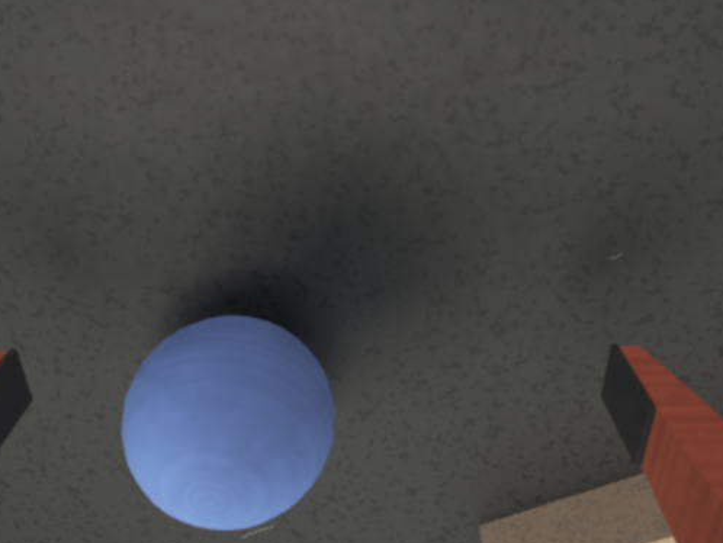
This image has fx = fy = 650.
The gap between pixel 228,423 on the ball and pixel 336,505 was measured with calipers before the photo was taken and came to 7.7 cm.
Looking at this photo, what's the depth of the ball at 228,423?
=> 11.5 cm
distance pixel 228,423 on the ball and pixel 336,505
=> 7.7 cm
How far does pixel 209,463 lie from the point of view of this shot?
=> 11.5 cm
